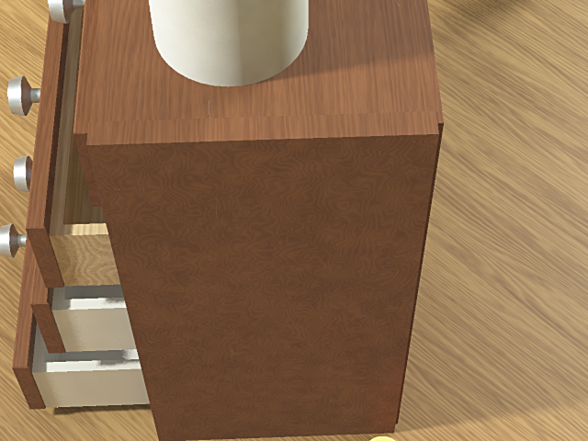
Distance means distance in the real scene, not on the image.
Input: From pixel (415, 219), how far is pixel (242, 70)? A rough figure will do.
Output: 5 inches or so.
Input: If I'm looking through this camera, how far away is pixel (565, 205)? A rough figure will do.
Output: About 41 inches from the camera.
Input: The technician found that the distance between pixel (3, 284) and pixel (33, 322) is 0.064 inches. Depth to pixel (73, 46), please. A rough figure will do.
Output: It's about 32 inches away.
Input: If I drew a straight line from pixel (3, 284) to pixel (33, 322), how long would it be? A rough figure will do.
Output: I think there's been a mix-up: it looks like 5 inches, not 0.064 inches.
